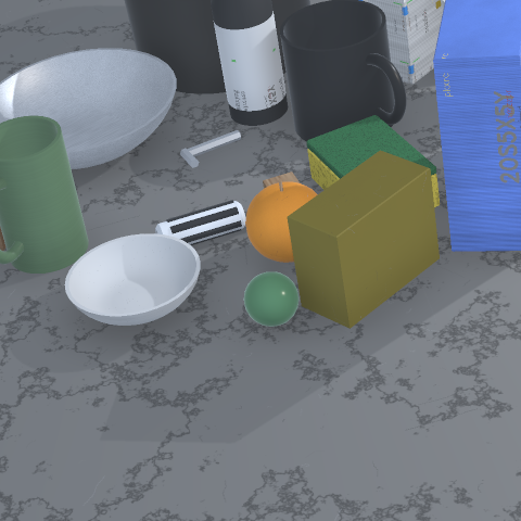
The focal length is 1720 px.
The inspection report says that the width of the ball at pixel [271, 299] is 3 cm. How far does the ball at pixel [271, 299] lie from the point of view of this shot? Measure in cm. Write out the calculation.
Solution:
True size = 3.0 cm (your figure)
Endpoints: (247, 286), (295, 311)
Apparent size = √((295 - 247)² + (311 - 286)²) = 54 px
Distance from the camera = focal length · true size / apparent size = 1720 · 3.0 / 54 = 95.6 cm
